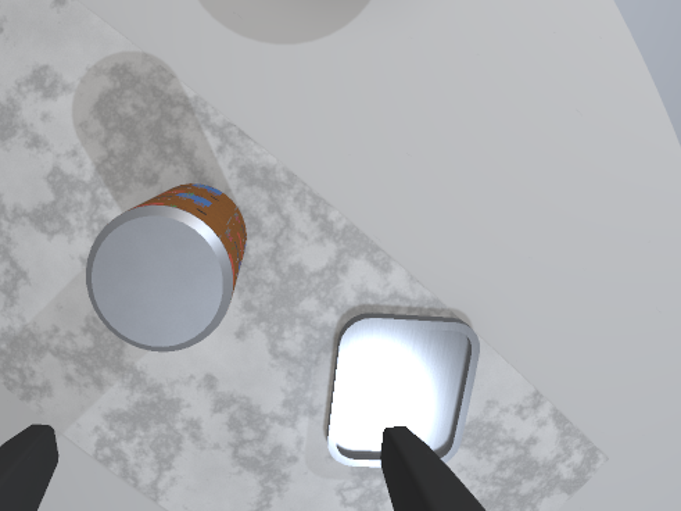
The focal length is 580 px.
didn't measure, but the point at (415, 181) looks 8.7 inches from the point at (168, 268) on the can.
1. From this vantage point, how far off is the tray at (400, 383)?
About 15.3 inches.
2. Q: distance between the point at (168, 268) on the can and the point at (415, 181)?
About 7.2 inches.
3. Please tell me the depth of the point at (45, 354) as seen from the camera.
About 14.2 inches.
